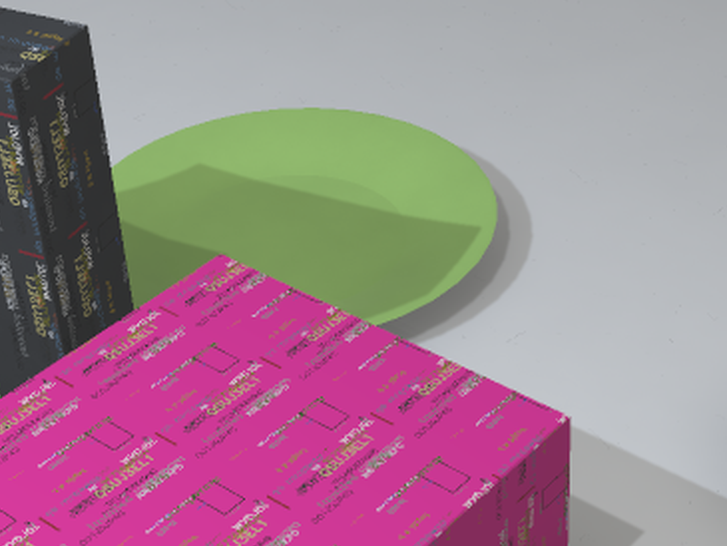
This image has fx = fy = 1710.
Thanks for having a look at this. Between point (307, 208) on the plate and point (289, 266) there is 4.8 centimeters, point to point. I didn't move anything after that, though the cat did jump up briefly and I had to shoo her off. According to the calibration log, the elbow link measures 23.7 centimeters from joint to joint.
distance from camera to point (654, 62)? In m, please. Depth: 0.917 m.
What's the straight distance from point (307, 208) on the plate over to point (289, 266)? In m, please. You said it's 0.048 m.
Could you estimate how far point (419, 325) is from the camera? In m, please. It's 0.736 m away.
